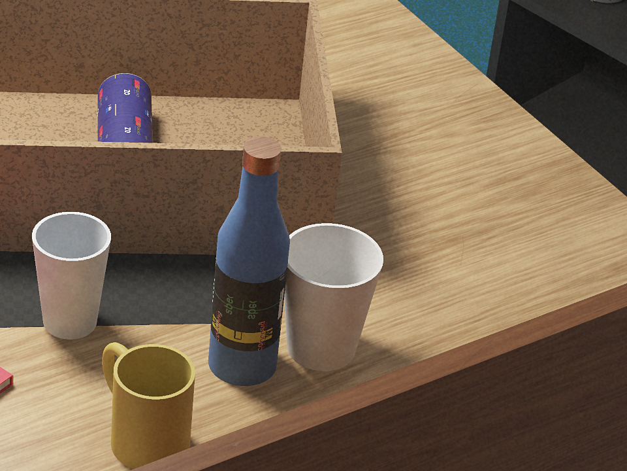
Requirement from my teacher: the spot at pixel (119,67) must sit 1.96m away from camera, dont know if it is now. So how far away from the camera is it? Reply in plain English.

The camera is 1.98m from the spot at pixel (119,67).

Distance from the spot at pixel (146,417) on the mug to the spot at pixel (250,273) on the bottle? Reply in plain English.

They're about 0.15m apart.

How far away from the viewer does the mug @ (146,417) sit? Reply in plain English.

Depth: 1.56m.

